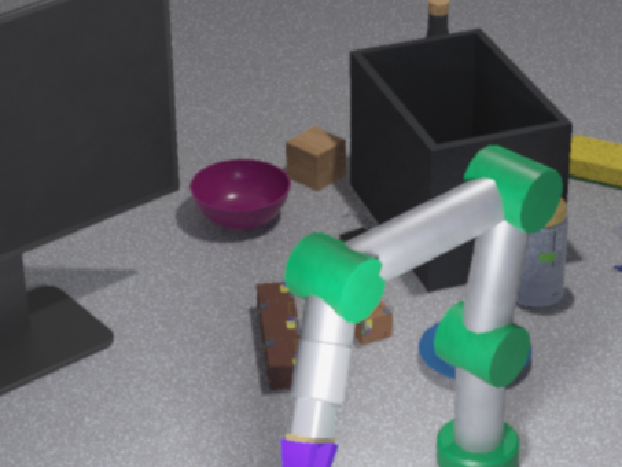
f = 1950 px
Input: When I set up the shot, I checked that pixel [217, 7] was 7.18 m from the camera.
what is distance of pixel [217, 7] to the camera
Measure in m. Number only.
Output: 7.18
